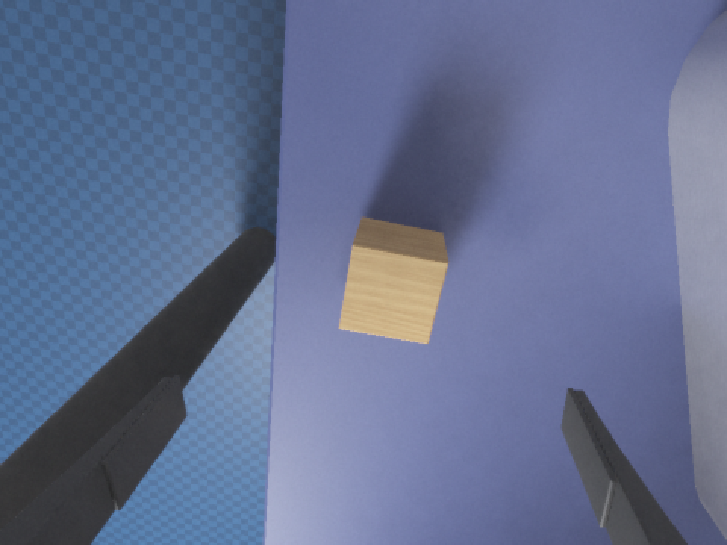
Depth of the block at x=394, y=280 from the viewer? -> Roughly 18.5 cm.
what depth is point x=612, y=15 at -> It's about 17.4 cm away.
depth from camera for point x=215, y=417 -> Around 123.4 cm.
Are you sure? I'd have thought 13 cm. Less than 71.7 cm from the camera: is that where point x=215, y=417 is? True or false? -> False
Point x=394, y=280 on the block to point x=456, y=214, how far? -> Approximately 5 cm.
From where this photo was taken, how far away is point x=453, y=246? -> Depth: 21.7 cm.
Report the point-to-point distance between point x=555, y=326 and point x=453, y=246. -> About 6.8 cm, straight-line.
